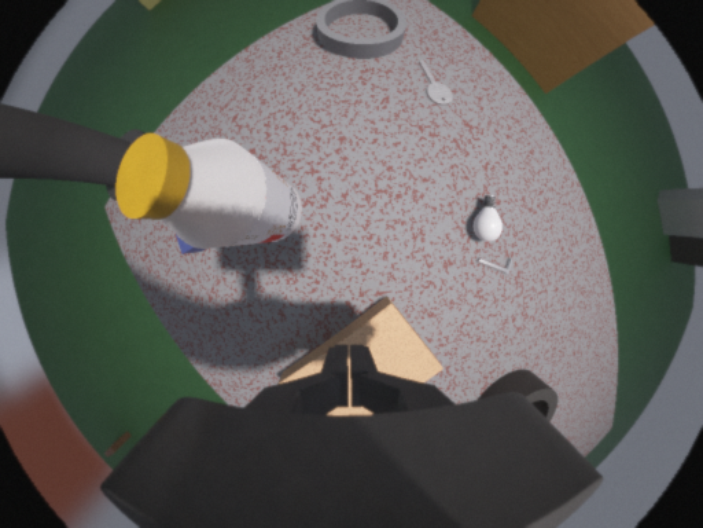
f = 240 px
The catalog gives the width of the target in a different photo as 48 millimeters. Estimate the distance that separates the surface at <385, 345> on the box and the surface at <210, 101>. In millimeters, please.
302 millimeters.

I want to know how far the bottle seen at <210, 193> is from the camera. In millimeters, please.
80 millimeters.

